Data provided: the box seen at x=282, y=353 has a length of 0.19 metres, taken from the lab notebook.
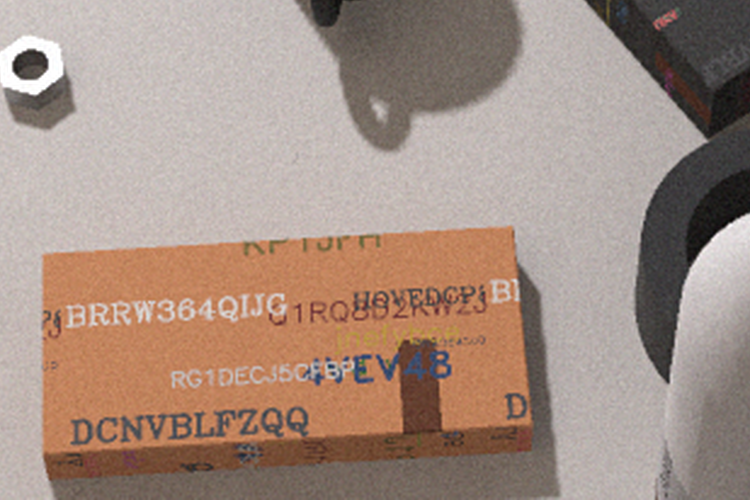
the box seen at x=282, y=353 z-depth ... 1.23 metres
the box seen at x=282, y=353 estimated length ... 0.19 metres
